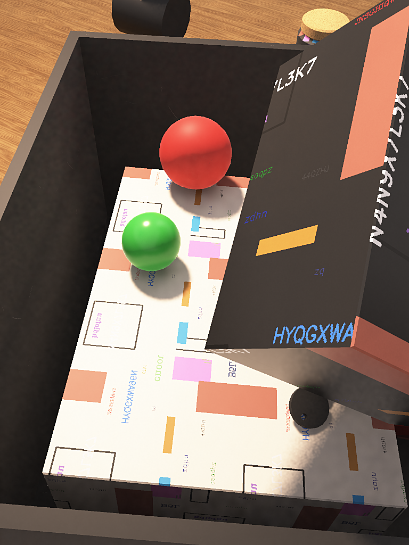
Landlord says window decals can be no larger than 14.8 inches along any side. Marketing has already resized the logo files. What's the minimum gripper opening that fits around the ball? 1.6 inches
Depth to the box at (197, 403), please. 13.4 inches
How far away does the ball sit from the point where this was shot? 15 inches
